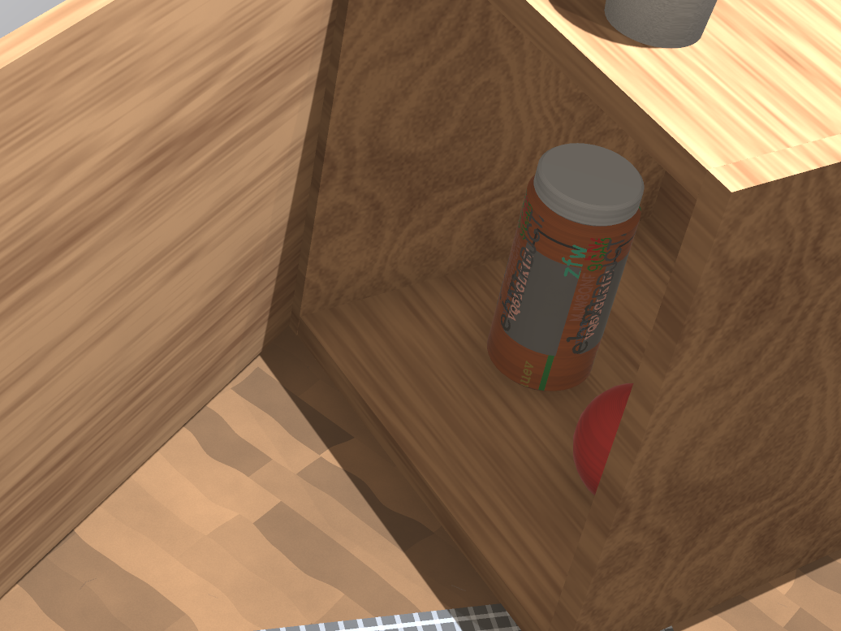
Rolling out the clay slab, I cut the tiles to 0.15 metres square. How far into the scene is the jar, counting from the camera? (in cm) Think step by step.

Actual size ~ 15.8 cm
Endpoints: (530, 387), (599, 146)
Size in pixels = sqrt((599 - 530)**2 + (387 - 146)**2) = 251 px
Focal length ~ 1660 px
Depth = focal length * actual size / size in pixels = 1660 * 15.8 / 251 = 104.5 cm
